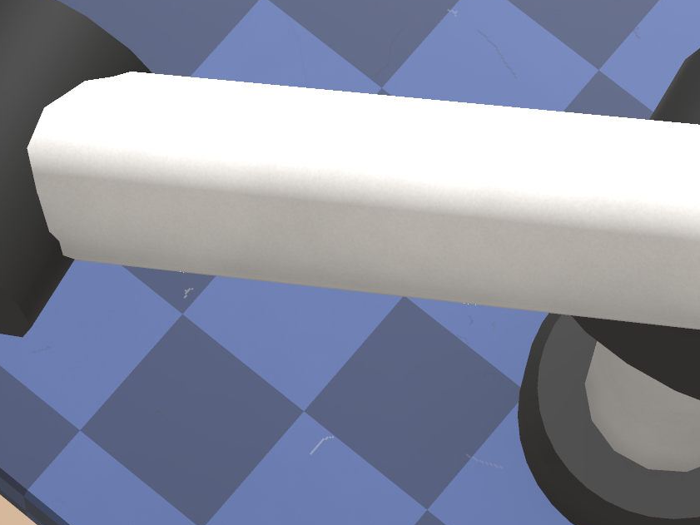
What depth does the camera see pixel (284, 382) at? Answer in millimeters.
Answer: 1293 mm
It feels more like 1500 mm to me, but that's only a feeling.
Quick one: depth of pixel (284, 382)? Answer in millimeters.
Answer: 1293 mm
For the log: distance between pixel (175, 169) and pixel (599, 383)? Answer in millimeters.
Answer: 203 mm
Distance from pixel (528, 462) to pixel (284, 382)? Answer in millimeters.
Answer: 83 mm
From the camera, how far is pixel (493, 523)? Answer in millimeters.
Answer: 1281 mm
